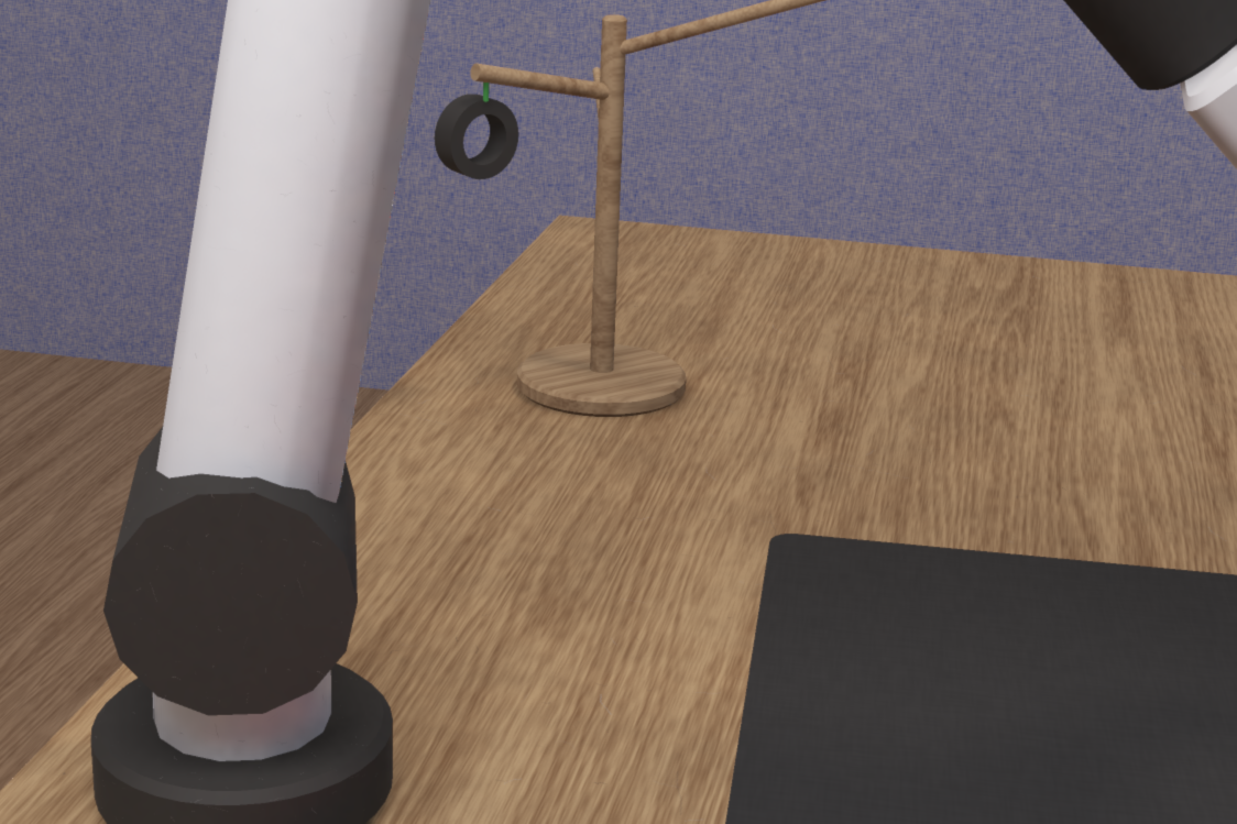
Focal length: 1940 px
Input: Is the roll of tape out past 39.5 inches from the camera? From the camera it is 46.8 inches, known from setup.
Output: Yes
